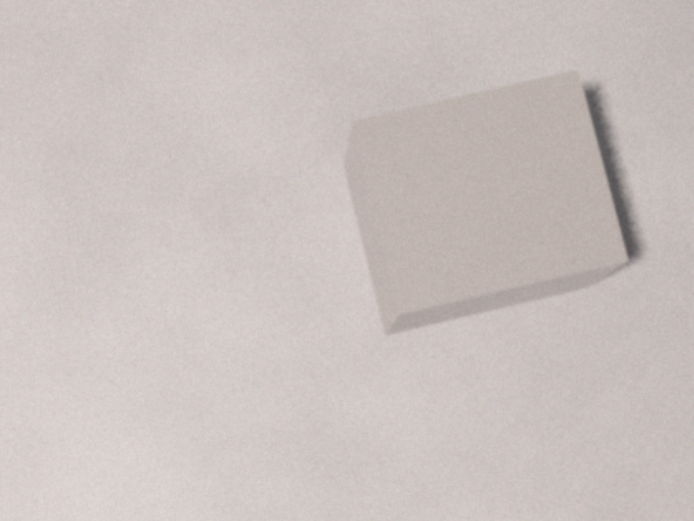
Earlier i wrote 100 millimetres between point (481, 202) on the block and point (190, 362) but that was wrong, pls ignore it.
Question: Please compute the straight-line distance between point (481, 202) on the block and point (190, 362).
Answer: ~65 millimetres

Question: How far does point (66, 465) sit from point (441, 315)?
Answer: ~74 millimetres

